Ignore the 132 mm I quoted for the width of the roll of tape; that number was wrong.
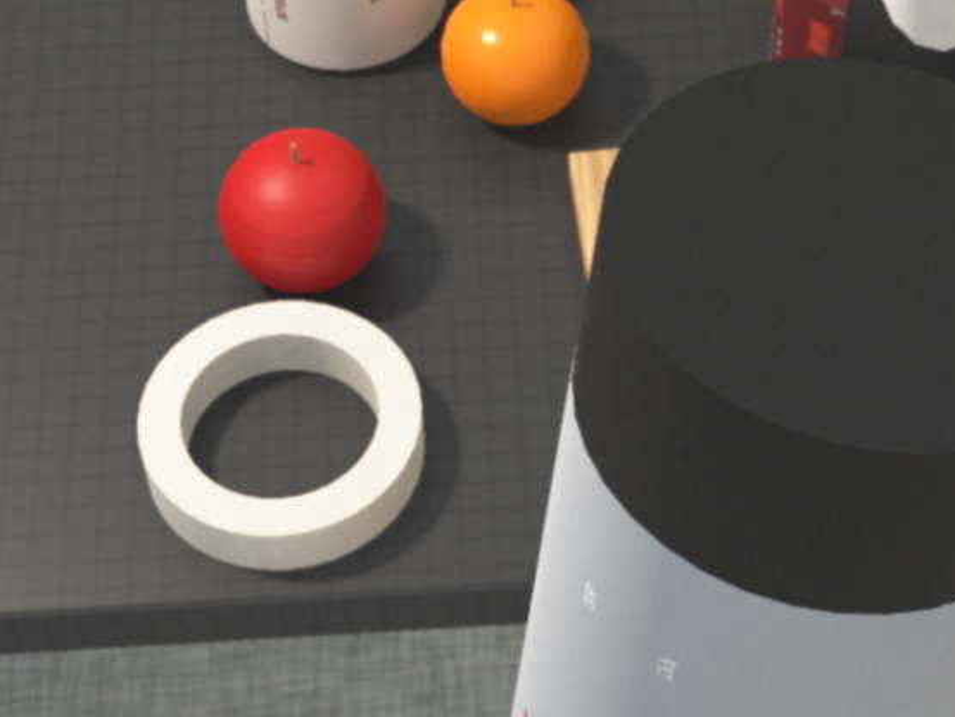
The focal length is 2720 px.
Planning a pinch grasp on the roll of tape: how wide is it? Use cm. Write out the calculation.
Depth ≈ 102.6 cm
Opposite edges: (143, 455), (419, 415)
Span in the image = √((419 - 143)² + (455 - 415)²) = 279 px
Physical span = depth × span in the image / focal length = 102.6 × 279 / 2720 = 10.5 cm
